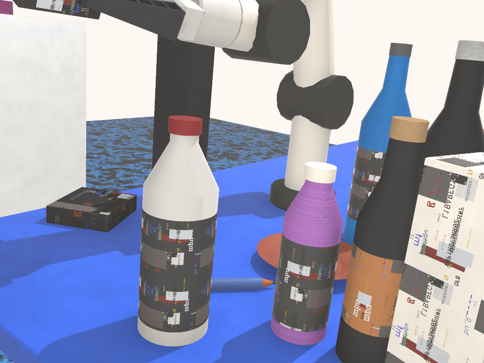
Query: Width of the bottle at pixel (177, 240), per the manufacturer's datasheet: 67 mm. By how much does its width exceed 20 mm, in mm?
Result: 47
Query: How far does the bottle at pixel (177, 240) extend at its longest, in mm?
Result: 213
